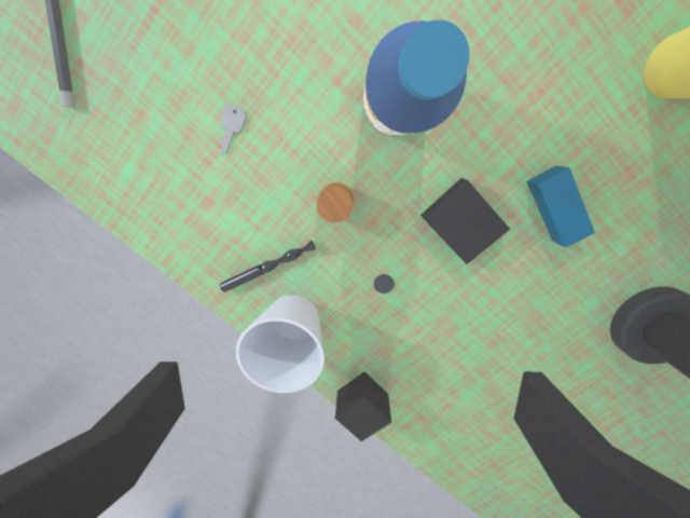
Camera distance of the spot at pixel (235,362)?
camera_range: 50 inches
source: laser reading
50 inches
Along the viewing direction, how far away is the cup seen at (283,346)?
~13.3 inches
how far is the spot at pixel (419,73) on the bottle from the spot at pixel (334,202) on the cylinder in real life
~6 inches
